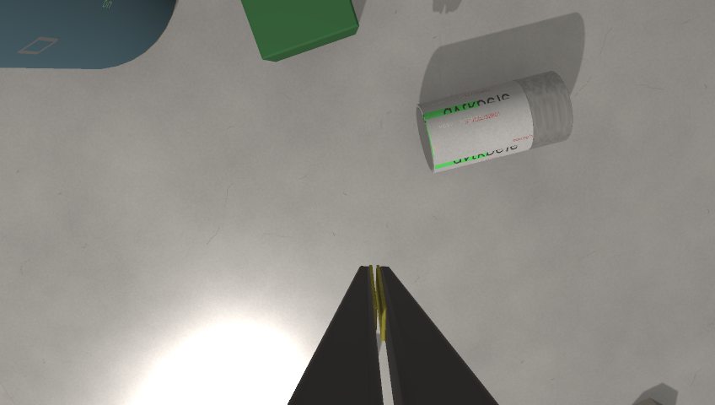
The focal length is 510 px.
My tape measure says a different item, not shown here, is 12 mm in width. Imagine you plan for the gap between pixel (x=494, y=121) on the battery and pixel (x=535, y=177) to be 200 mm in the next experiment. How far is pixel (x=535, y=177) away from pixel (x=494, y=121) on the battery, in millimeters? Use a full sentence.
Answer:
Between pixel (x=494, y=121) on the battery and pixel (x=535, y=177), the distance is 45 millimetres.
